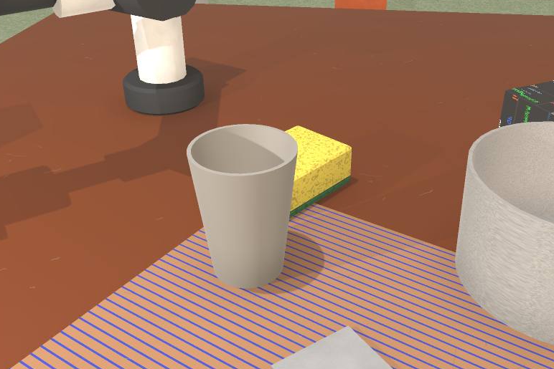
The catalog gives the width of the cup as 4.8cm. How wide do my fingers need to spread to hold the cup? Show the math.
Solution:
Physical size: about 4.8 cm, as given
So the width is 4.8 cm.
